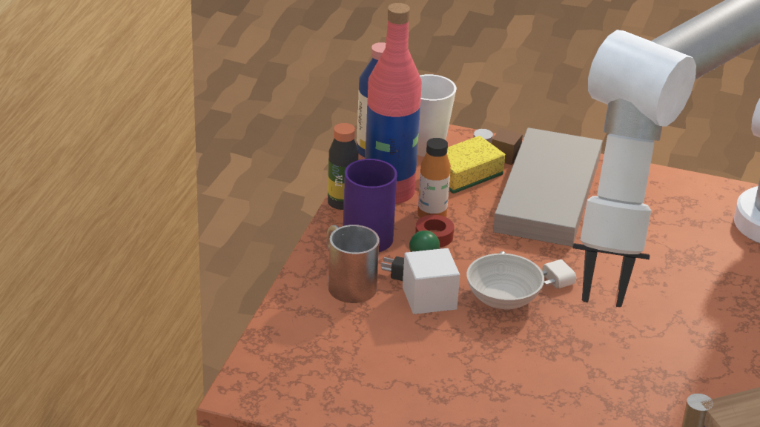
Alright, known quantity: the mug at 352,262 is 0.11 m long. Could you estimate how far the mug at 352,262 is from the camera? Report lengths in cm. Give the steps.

Actual span = 11.0 cm (your figure)
Edge pixels: (352, 224), (352, 302)
Span in pixels = 302 - 224 = 78 px
Focal length ~ 1690 px
Distance from the camera = focal length * actual span / span in pixels = 1690 * 11.0 / 78 = 238.3 cm
